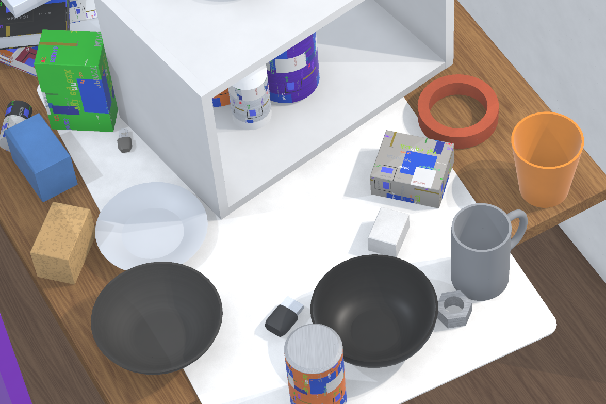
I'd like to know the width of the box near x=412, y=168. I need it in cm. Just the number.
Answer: 9
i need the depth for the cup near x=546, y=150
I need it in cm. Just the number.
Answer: 235
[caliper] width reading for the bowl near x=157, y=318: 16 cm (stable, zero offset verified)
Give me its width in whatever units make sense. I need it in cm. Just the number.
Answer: 16
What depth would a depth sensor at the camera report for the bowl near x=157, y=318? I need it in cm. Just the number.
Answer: 231
